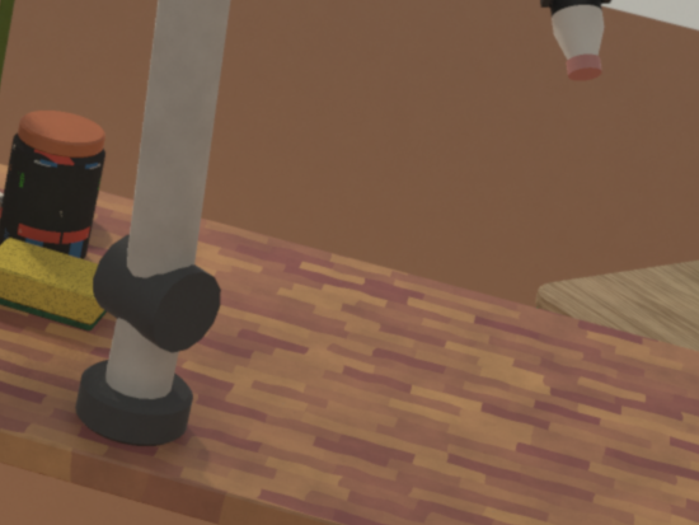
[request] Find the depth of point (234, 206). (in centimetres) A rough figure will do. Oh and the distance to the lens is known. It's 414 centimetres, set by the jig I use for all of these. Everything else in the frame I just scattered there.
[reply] 414
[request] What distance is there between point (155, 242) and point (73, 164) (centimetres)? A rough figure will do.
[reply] 27
